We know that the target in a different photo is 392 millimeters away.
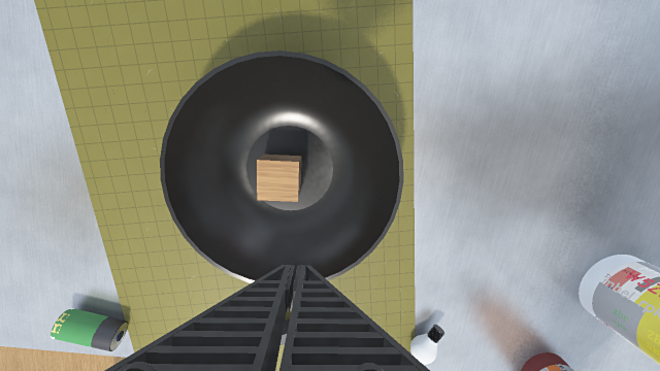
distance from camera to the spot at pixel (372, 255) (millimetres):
275
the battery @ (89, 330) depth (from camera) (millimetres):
259
